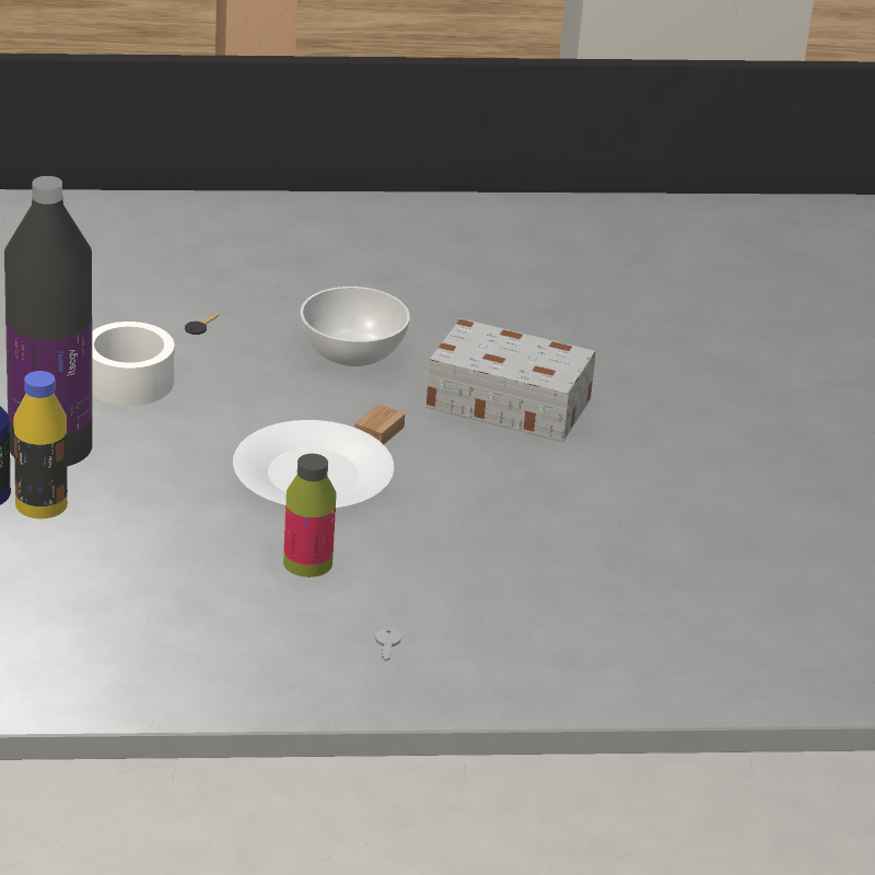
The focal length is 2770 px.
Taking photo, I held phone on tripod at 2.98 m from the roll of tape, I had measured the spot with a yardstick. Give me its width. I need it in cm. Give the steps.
Depth ≈ 298.0 cm (from the question)
Edge pixels: (92, 363), (173, 363)
Apparent size = 173 - 92 = 81 px
True size = depth · apparent size / focal length = 298.0 · 81 / 2770 = 8.7 cm
